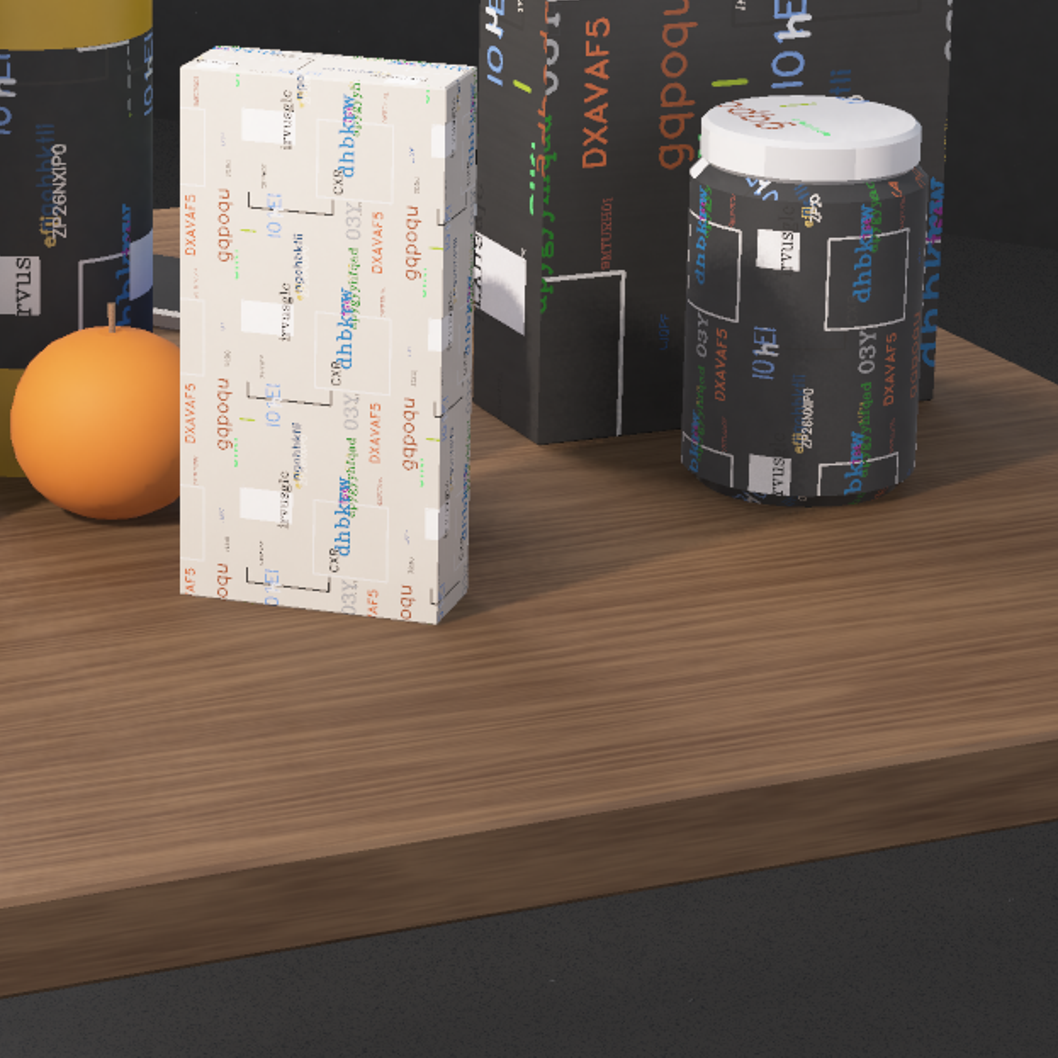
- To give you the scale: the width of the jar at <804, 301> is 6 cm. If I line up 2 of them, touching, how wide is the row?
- 12 cm.
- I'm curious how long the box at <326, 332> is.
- Around 13 cm.
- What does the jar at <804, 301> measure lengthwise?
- Around 11 cm.
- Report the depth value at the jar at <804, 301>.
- Around 115 cm.
